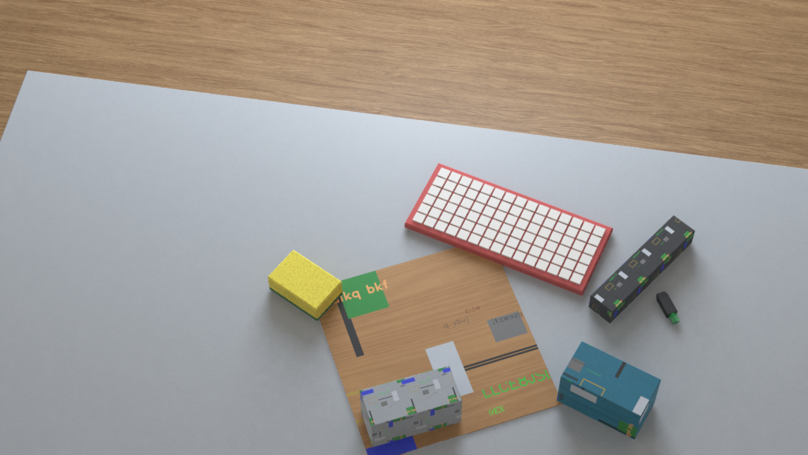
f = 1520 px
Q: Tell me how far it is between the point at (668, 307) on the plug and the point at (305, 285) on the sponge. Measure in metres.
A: 0.55 m
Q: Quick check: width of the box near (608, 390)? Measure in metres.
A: 0.13 m
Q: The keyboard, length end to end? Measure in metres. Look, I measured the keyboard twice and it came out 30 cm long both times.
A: 0.3 m
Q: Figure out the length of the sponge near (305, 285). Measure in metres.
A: 0.1 m
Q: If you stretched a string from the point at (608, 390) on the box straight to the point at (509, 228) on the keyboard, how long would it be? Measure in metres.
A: 0.34 m
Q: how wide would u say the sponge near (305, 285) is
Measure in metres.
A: 0.07 m
